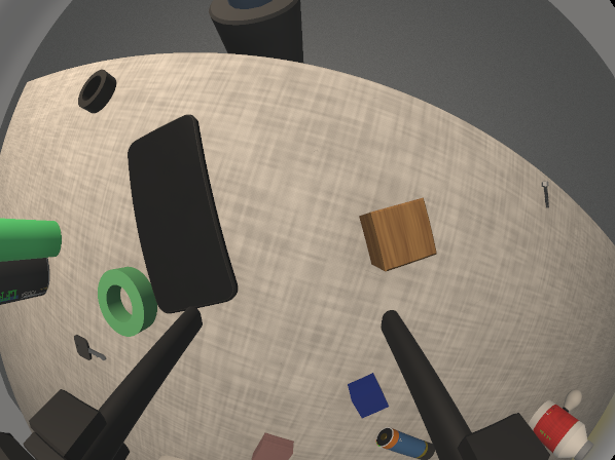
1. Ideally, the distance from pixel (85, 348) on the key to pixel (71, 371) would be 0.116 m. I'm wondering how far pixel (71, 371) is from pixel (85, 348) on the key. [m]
0.086
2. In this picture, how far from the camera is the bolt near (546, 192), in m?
0.156
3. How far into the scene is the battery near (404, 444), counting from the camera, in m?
0.141
